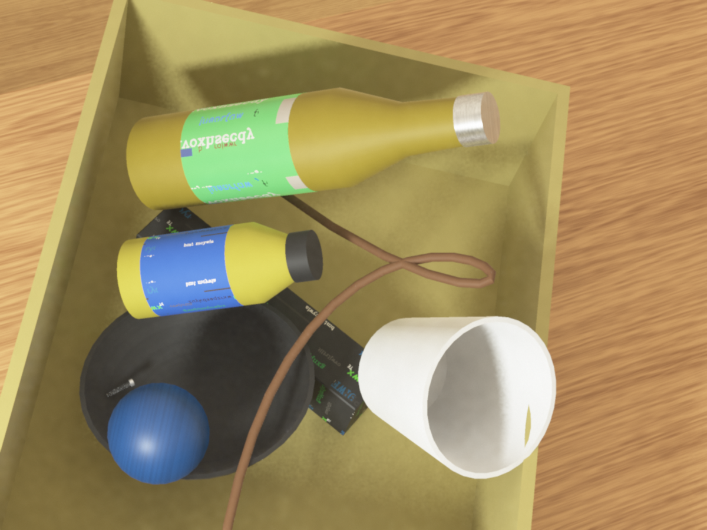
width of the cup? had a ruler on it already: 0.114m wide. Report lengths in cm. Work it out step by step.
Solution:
Actual size = 11.4 cm (your figure)
Answer: 11.4 cm
